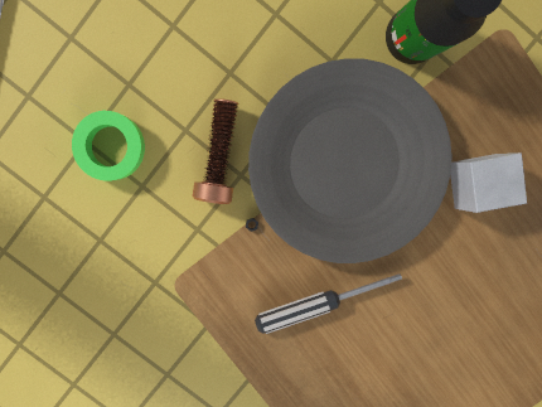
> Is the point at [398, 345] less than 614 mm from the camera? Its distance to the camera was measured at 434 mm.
Yep.
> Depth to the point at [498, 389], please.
Approx. 445 mm.
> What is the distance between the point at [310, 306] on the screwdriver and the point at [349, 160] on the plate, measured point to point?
Approx. 120 mm.
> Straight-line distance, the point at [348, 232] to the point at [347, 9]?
Approx. 173 mm.
